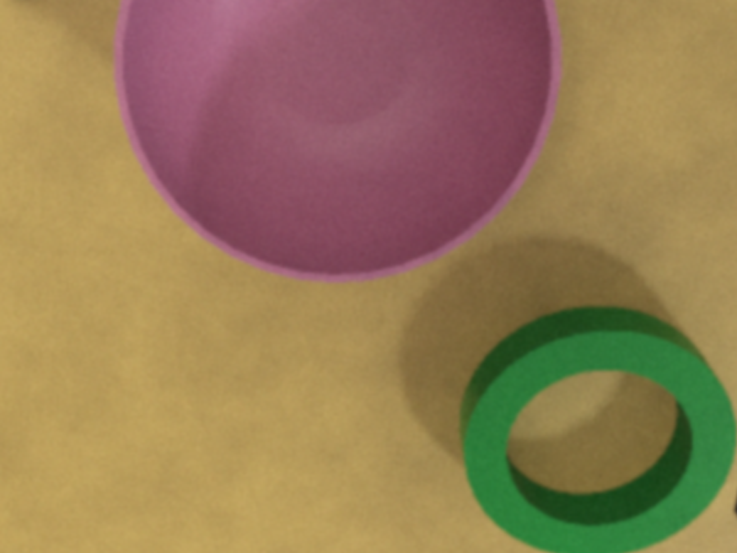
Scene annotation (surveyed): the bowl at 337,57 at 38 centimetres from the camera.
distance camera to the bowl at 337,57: 38 centimetres.
